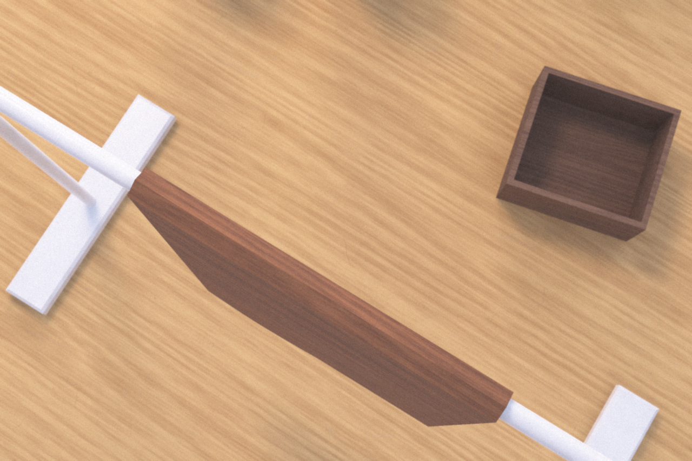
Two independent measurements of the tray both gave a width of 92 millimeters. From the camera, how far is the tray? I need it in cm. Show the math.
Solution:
Real size = 9.2 cm (as stated)
Edges: (517, 131), (660, 178)
Apparent size = √((660 − 517)² + (178 − 131)²) = 151 px
Focal length ≈ 1030 px
Distance = focal length × real size / apparent size = 1030 × 9.2 / 151 = 62.8 cm
